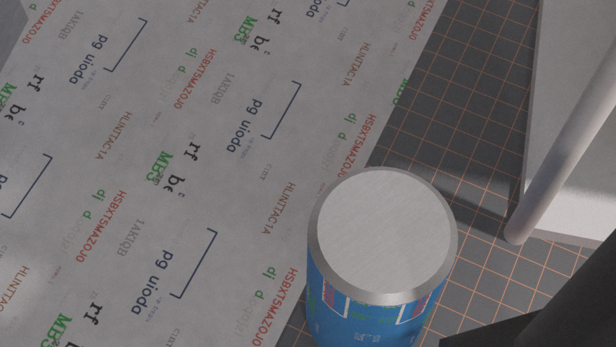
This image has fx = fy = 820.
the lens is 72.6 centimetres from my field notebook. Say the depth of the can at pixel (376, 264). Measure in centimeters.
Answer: 35
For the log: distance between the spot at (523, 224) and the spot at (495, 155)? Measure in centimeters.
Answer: 6.6
